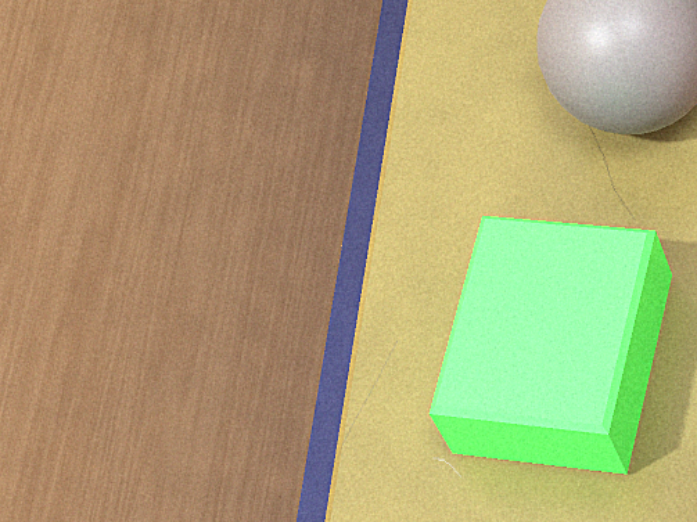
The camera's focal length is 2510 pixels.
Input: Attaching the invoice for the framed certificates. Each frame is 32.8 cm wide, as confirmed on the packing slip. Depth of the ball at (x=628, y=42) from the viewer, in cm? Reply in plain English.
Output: The depth of the ball at (x=628, y=42) is 52.2 cm.
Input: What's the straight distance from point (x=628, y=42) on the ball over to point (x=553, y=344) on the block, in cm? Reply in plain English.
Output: The 3D distance between point (x=628, y=42) on the ball and point (x=553, y=344) on the block comes to 6.6 cm.
